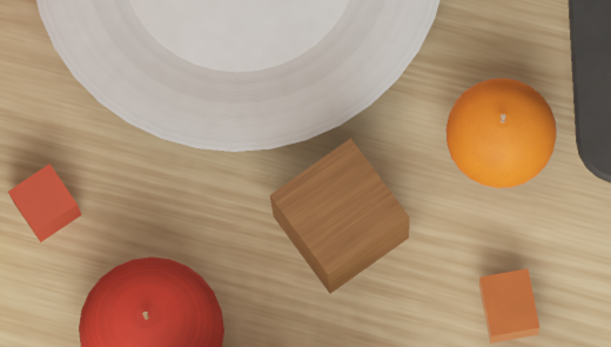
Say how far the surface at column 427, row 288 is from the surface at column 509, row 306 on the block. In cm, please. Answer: 5
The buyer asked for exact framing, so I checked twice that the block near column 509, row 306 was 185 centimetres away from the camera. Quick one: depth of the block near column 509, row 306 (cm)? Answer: 185
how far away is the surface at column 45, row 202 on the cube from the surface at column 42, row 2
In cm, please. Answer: 12
